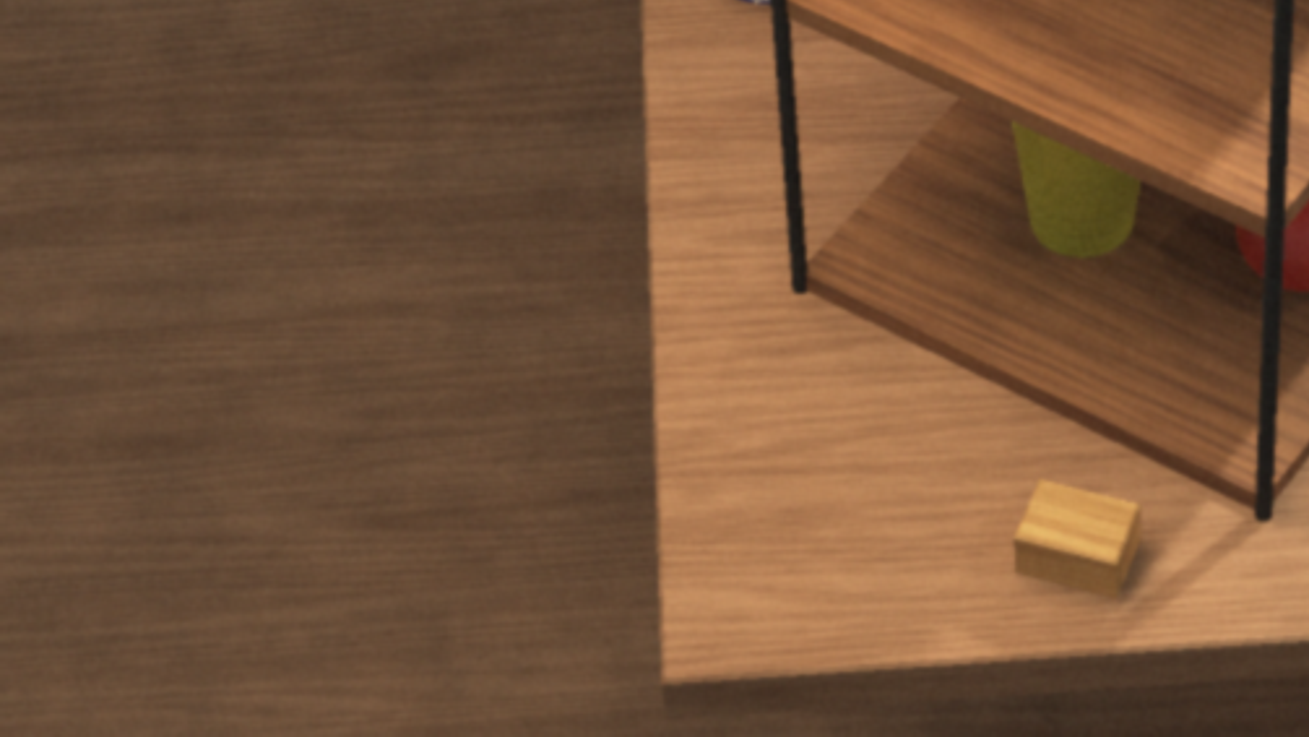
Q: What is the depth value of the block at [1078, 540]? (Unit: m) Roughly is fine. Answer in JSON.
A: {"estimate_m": 2}
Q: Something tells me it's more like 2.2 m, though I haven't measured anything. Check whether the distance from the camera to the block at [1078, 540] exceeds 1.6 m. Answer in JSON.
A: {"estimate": true}
